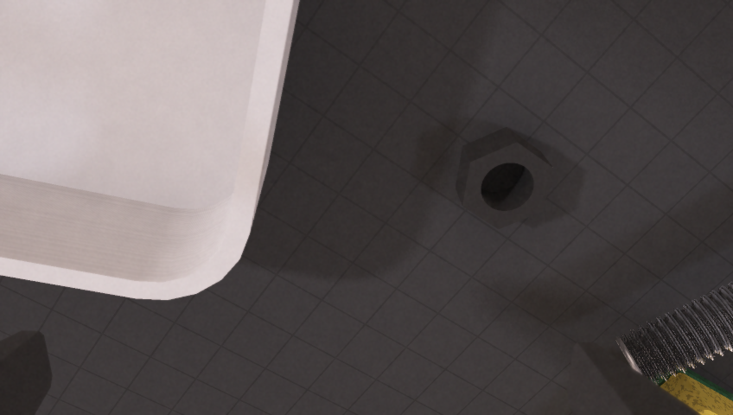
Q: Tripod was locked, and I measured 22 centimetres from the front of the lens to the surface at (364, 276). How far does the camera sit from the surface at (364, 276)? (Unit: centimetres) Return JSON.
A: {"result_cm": 22}
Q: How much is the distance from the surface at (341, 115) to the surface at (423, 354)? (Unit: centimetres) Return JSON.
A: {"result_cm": 10}
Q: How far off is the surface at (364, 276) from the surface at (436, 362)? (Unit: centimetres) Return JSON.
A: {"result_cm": 5}
